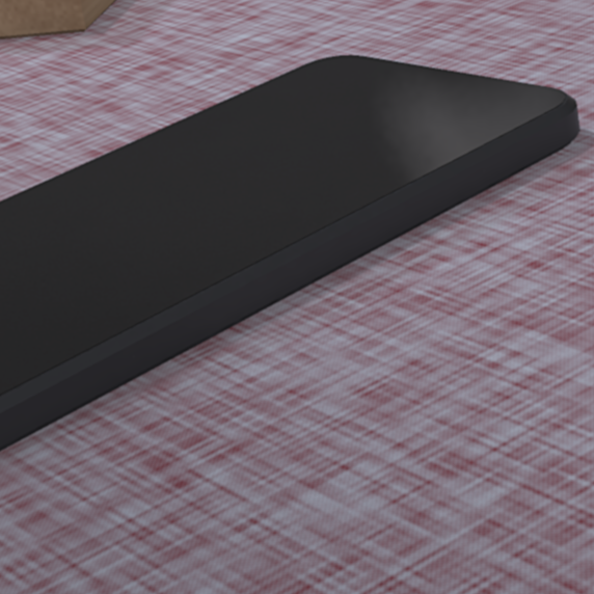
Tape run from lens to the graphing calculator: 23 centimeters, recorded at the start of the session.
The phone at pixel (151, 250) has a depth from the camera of 34.3 centimeters.
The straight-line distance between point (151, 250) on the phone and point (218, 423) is 5.2 centimeters.
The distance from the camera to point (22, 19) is 50.2 centimeters.
